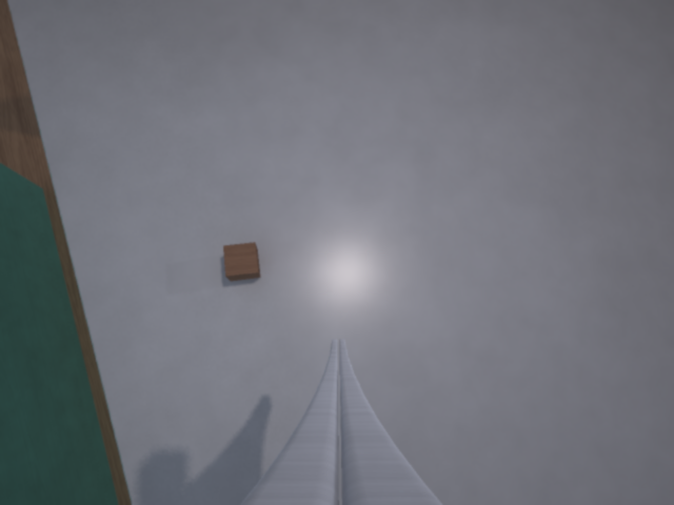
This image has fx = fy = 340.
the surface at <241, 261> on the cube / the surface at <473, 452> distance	33.7 centimeters.
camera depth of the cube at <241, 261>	37 centimeters.
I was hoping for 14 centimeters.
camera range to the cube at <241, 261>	37 centimeters.
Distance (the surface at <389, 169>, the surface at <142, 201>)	30.9 centimeters.
